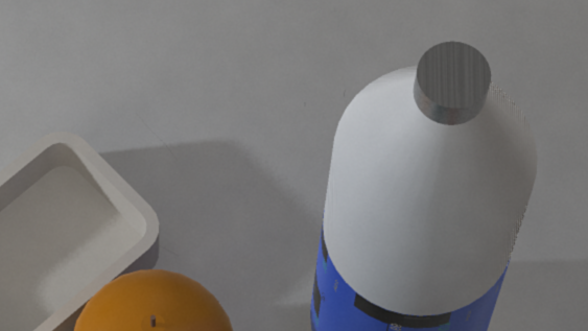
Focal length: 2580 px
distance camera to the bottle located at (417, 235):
1093 millimetres
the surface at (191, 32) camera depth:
1395 millimetres
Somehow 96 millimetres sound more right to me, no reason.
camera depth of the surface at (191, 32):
1395 millimetres
